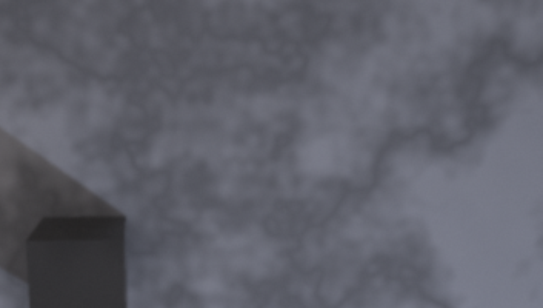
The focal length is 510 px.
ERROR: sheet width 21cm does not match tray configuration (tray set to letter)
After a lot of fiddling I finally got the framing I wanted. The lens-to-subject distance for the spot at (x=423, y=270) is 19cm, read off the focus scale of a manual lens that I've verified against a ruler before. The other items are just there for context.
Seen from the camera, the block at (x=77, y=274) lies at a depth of 13cm.
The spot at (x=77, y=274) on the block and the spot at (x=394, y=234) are 11cm apart.
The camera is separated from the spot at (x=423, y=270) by 19cm.
